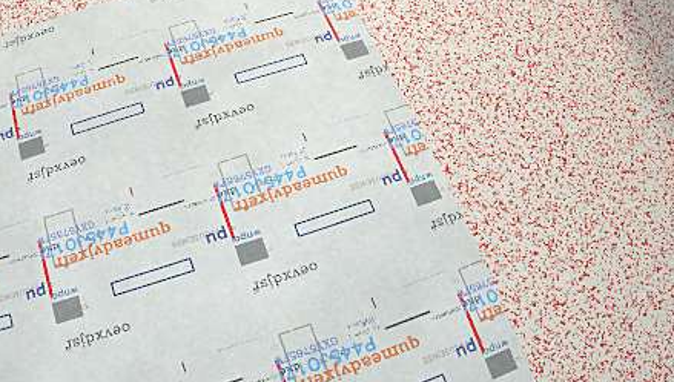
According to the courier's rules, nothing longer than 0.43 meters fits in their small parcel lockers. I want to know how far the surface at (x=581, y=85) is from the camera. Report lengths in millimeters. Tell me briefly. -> Roughly 271 mm.
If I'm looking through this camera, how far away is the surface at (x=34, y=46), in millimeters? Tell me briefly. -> About 253 mm.
